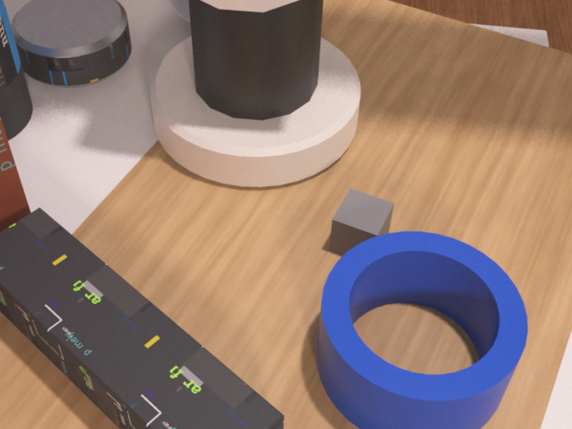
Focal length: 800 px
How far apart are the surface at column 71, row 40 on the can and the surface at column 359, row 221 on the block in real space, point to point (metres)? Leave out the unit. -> 0.255
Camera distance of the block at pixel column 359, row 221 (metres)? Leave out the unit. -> 0.468
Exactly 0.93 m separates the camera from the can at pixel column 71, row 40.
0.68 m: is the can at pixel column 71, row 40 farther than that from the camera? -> Yes.
